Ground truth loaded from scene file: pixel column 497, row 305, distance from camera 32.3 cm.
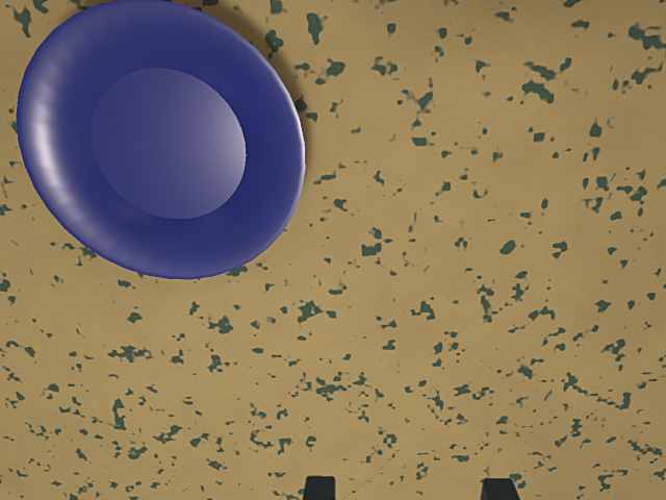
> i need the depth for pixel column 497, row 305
32.3 cm.
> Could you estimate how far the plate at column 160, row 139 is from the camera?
28.2 cm.
